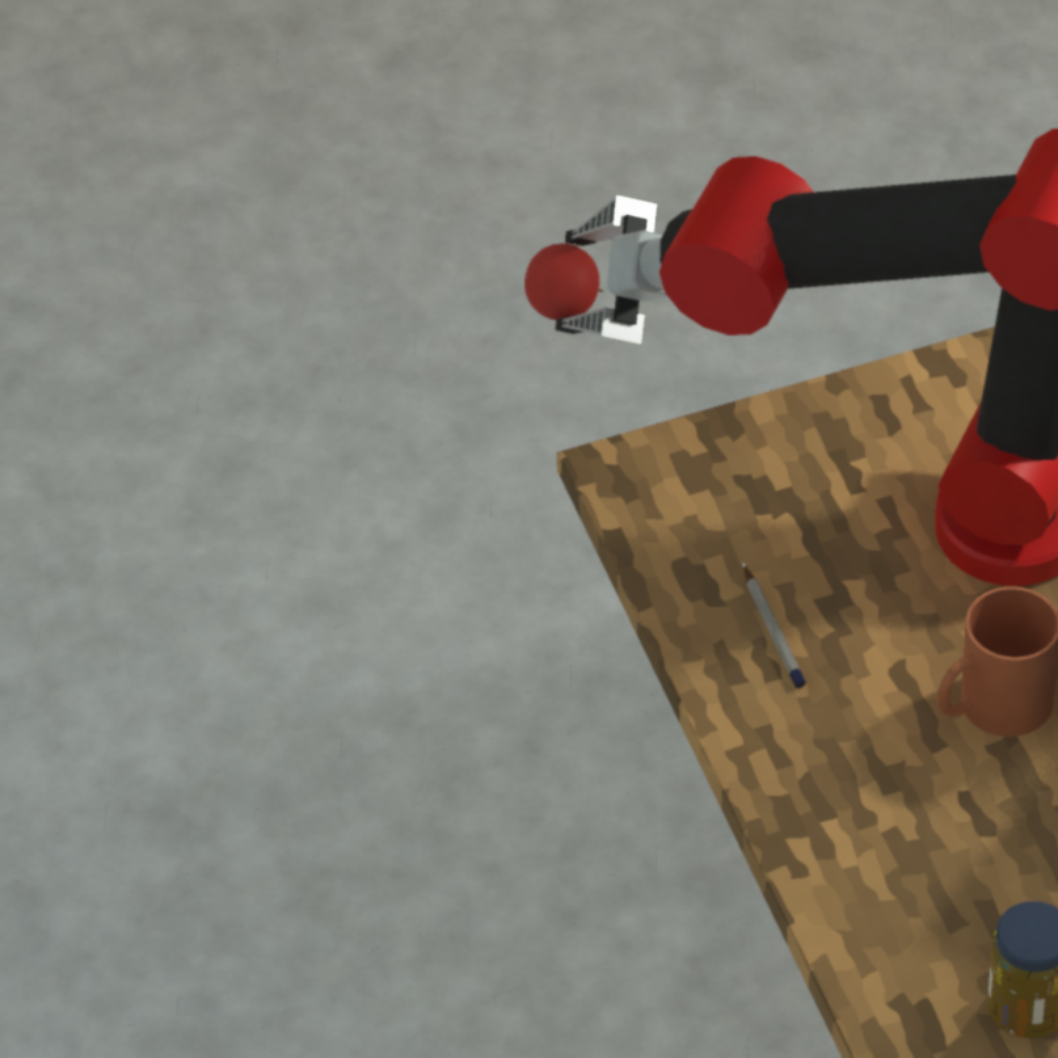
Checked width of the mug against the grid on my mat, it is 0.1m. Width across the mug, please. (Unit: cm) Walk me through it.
True span ≈ 10.0 cm (from the question)
No estimate is needed, so the answer is 10.0 cm.
